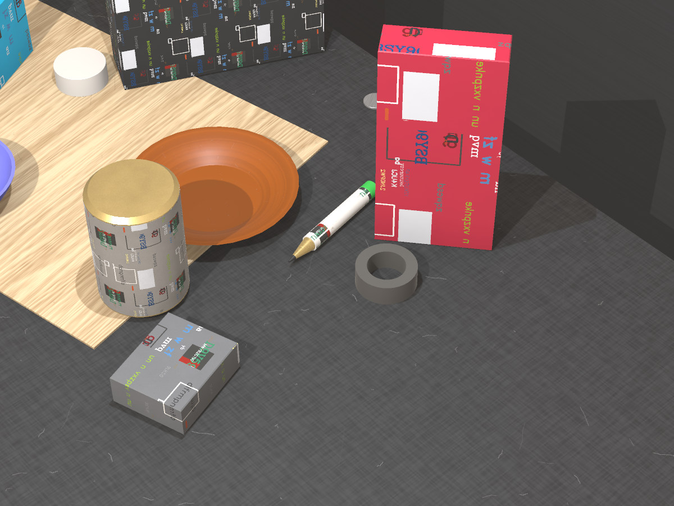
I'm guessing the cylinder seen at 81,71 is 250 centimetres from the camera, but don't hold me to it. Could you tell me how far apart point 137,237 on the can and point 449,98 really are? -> Around 25.9 centimetres.
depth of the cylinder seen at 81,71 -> 138.8 centimetres, roughly.
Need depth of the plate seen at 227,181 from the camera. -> Maybe 130.5 centimetres.
